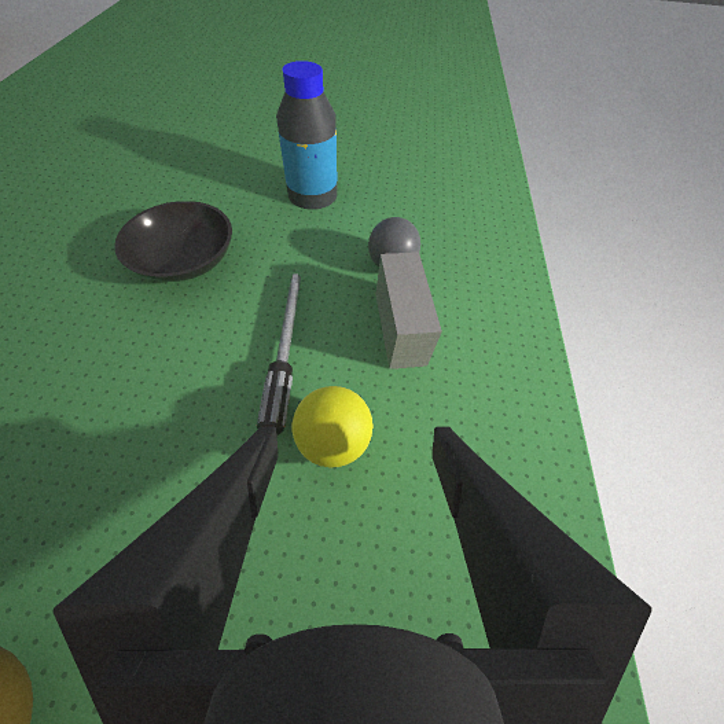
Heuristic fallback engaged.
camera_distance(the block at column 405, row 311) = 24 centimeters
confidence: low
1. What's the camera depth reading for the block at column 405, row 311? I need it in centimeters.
22.1 centimeters
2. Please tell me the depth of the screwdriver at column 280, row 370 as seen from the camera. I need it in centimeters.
22.4 centimeters
